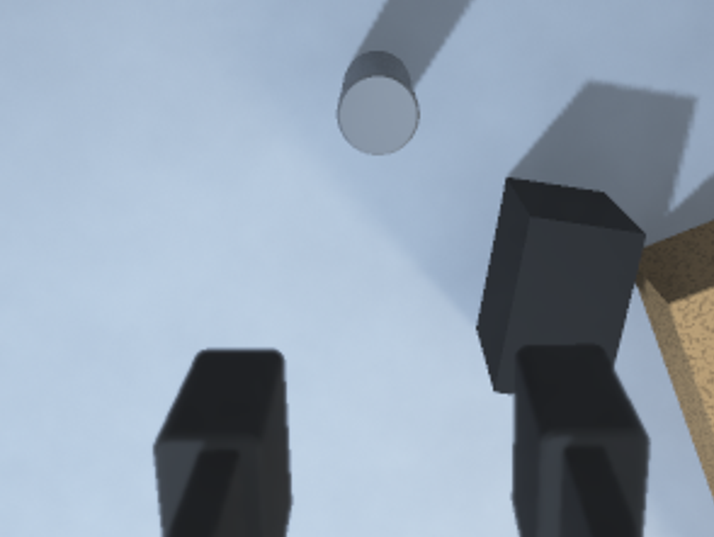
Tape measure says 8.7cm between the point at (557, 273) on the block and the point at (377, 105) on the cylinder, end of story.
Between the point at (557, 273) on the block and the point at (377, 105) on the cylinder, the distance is 8.7cm.
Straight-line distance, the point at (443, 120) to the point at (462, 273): 6.4cm.
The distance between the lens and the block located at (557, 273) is 32.3cm.
